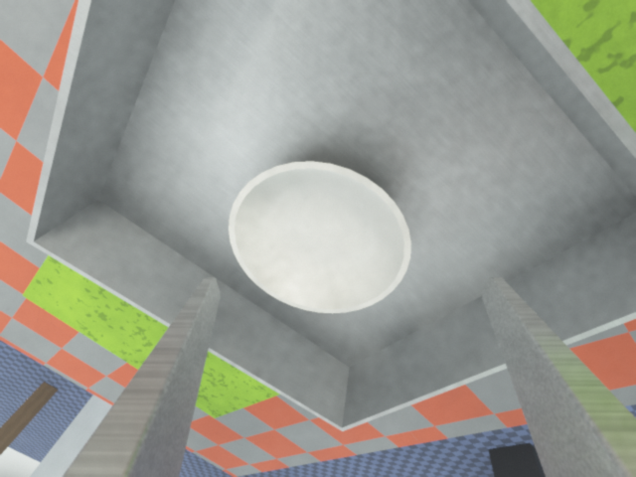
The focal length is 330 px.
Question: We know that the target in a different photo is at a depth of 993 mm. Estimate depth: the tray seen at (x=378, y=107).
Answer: approximately 137 mm

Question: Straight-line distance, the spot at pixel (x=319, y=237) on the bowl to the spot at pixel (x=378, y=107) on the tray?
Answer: approximately 71 mm

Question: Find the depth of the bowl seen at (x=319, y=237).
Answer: approximately 175 mm

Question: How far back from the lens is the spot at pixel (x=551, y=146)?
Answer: approximately 133 mm

